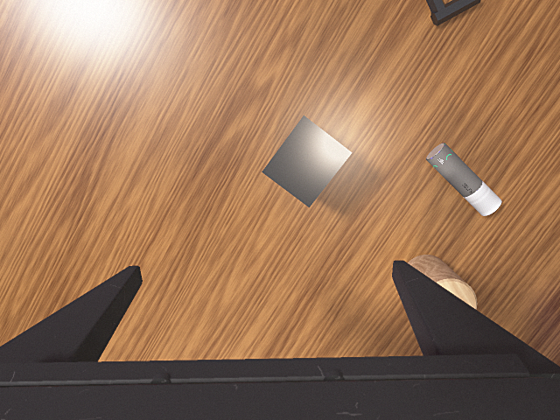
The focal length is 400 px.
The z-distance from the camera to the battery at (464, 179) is 23.4 cm.
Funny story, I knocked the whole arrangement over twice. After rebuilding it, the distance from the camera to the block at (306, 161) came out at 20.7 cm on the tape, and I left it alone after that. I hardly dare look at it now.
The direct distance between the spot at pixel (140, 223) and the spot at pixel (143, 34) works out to 11.6 cm.
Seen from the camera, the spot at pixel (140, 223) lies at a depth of 26.5 cm.
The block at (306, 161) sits 20.7 cm from the camera.
